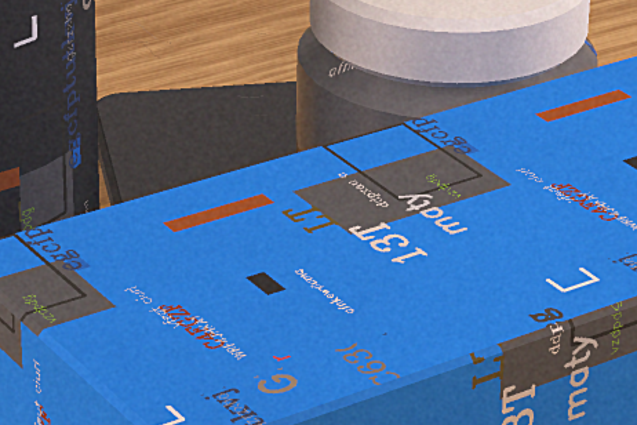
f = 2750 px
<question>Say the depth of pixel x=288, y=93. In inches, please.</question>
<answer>around 31.5 inches</answer>
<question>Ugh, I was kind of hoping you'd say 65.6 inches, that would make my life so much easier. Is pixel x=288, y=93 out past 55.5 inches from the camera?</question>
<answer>nope</answer>
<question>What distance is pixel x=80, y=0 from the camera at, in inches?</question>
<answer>around 21.4 inches</answer>
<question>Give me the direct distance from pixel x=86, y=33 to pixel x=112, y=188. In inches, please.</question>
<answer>around 8 inches</answer>
